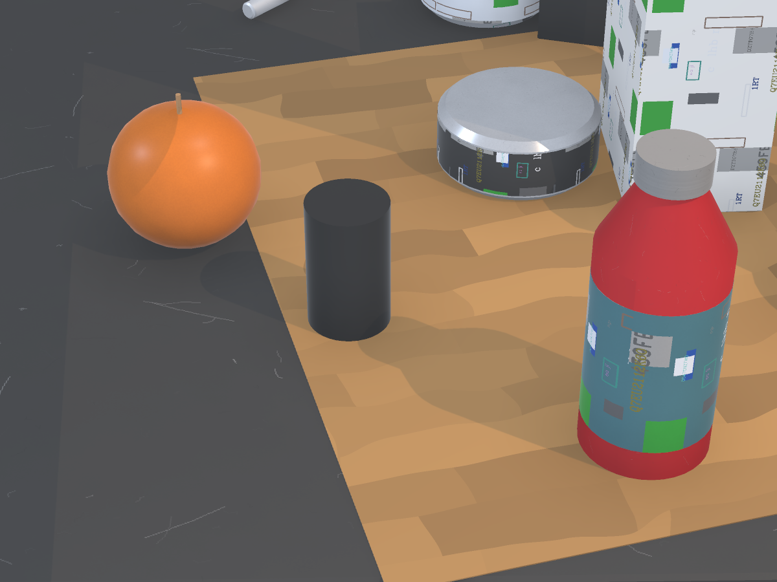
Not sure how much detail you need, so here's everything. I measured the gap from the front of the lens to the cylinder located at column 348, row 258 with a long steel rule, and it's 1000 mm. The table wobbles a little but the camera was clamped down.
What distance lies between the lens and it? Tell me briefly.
1000 mm, going by the figure you gave.
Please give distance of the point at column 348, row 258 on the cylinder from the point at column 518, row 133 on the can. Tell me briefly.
It comes to 201 mm.
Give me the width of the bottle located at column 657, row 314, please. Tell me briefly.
74 mm wide.
